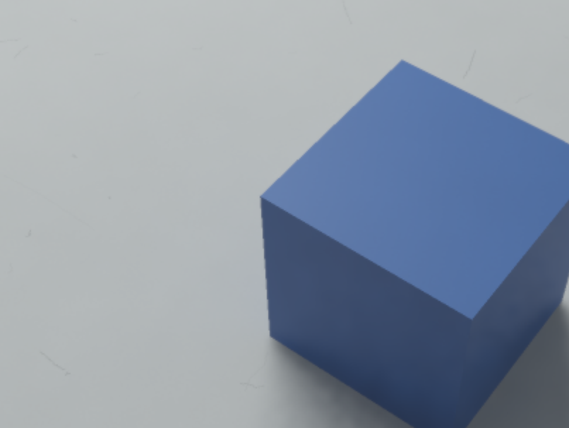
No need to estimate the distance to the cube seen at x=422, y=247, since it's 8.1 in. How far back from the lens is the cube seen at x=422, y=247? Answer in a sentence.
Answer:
The camera is 8.1 in from the cube seen at x=422, y=247.
